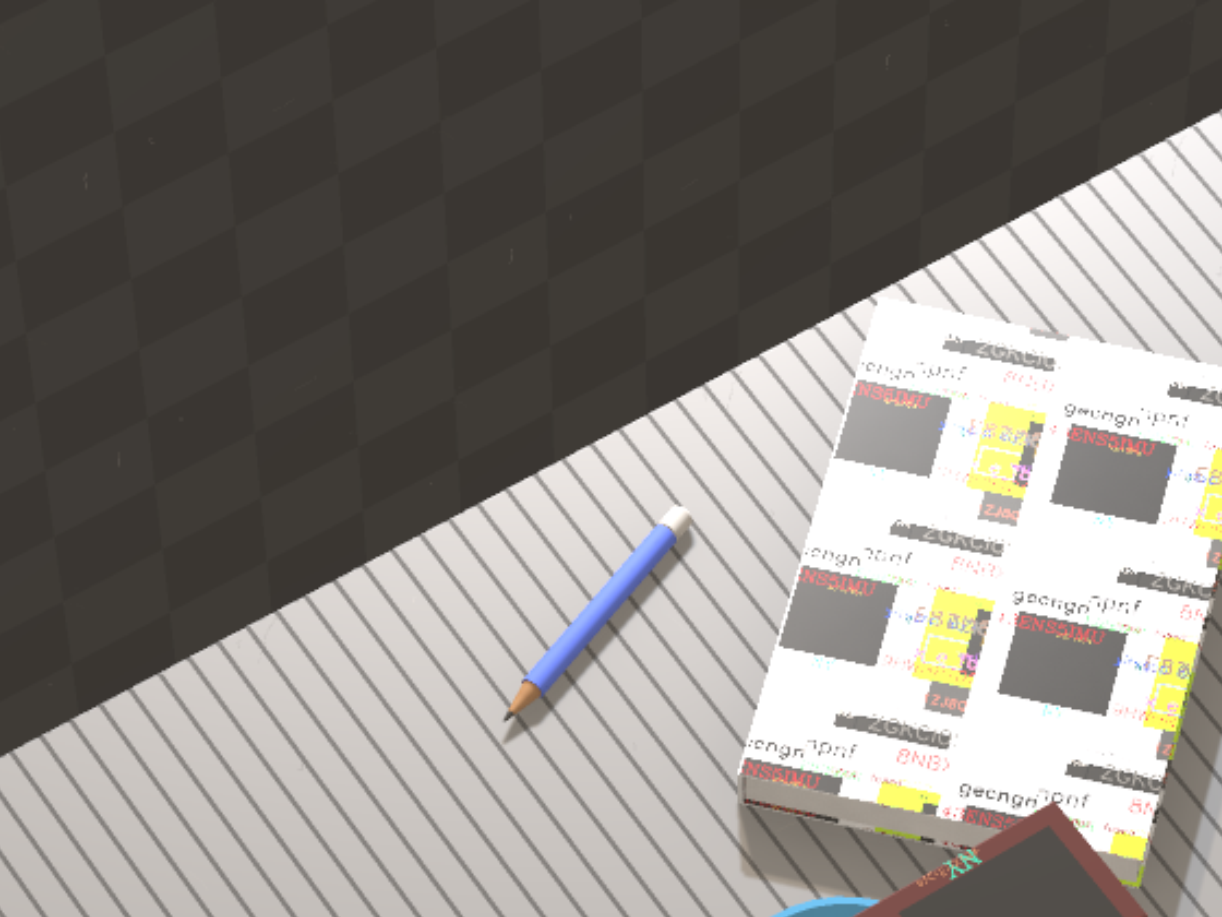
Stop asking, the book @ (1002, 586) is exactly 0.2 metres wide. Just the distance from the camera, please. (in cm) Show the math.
Physical size ≈ 20.0 cm, as given
Endpoints: (807, 539), (1200, 641)
Apparent size = √((1200 - 807)² + (641 - 539)²) = 406 px
Focal length ≈ 7230 px
Depth = focal length · physical size / apparent size = 7230 · 20.0 / 406 = 356.2 cm
